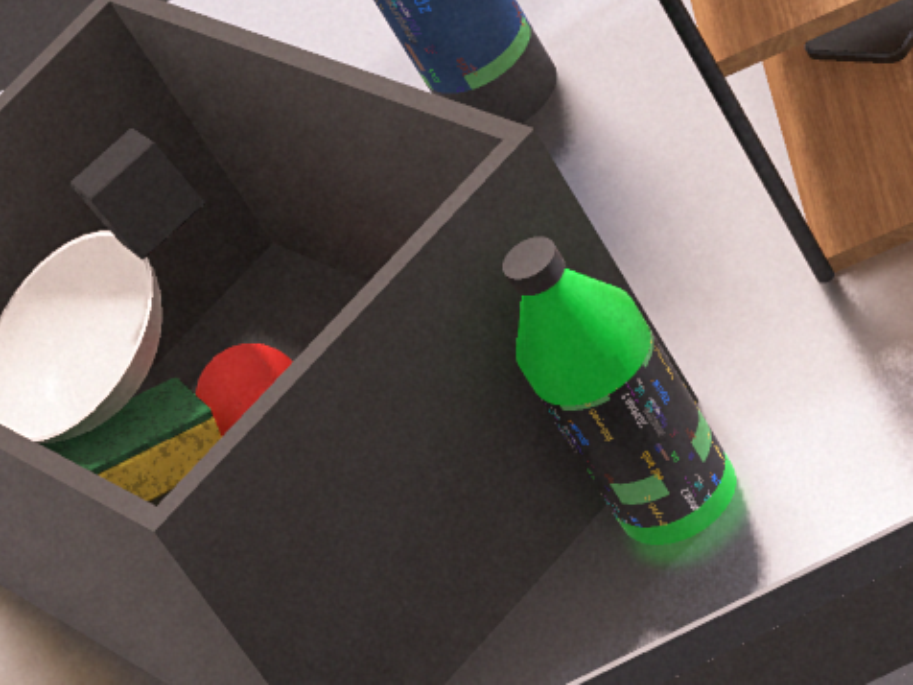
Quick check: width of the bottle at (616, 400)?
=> 0.07 metres
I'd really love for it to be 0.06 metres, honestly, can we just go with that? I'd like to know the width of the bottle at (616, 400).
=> 0.07 metres
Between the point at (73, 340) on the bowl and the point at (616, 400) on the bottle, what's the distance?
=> 0.42 metres
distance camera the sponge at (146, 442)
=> 2.21 metres
